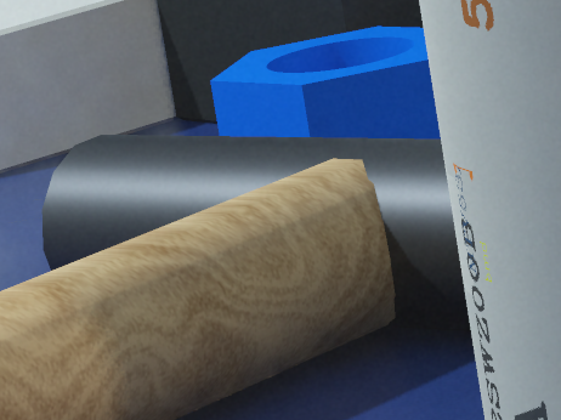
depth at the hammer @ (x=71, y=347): 613 mm
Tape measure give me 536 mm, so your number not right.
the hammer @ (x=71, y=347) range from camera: 536 mm
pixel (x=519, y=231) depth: 486 mm
